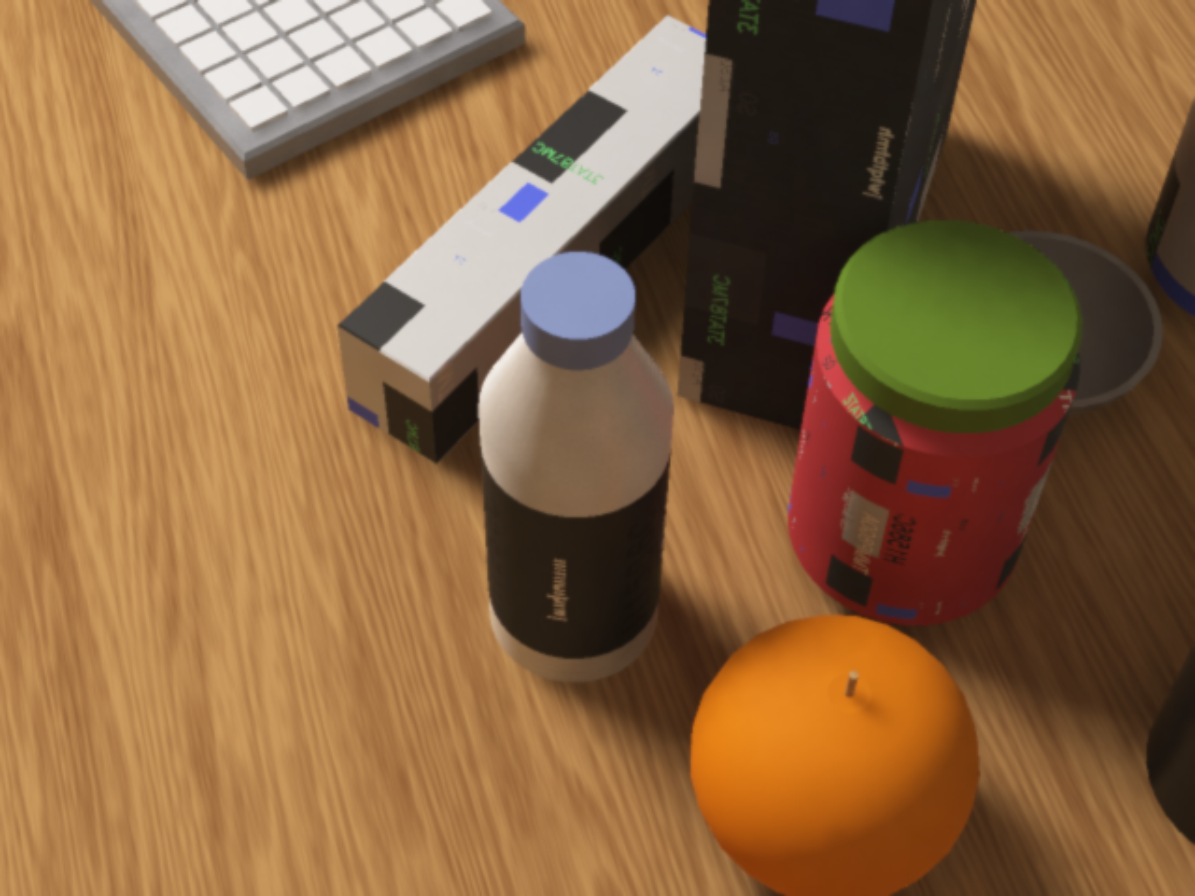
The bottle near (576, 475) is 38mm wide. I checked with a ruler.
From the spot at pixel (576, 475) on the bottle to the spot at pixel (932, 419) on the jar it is 74mm.
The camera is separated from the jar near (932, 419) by 400mm.
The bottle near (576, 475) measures 38mm across.
